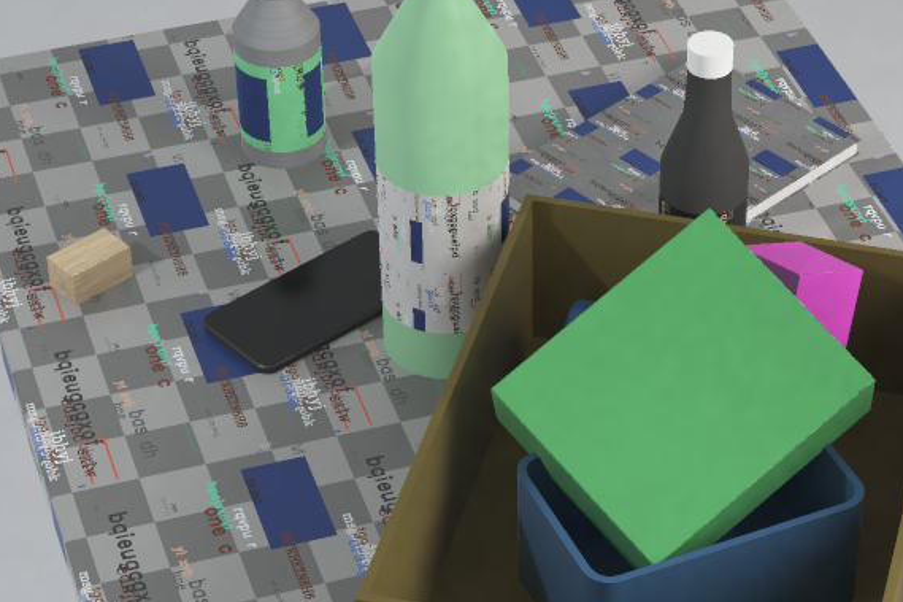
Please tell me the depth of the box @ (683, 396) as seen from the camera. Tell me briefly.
Roughly 1.78 m from the viewpoint.
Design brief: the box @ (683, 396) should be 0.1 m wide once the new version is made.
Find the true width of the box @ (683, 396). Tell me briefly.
Probably around 0.19 m.
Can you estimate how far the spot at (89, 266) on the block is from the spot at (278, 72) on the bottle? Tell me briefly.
~0.21 m
